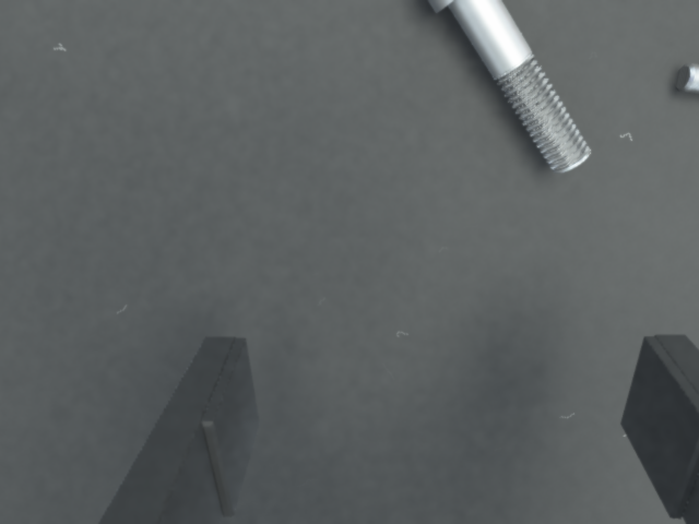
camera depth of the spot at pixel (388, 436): 15 centimetres
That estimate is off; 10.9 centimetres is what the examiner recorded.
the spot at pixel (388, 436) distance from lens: 10.9 centimetres
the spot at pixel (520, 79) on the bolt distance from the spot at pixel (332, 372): 6.3 centimetres
